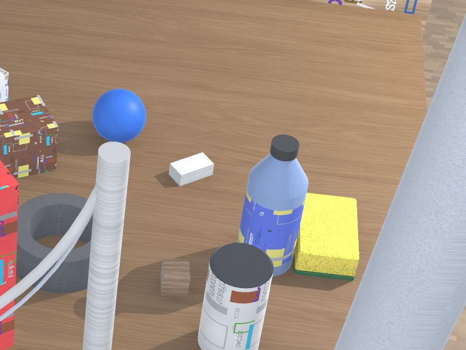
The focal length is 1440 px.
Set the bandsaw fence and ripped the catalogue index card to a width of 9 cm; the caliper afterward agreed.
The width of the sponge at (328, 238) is 7 cm.
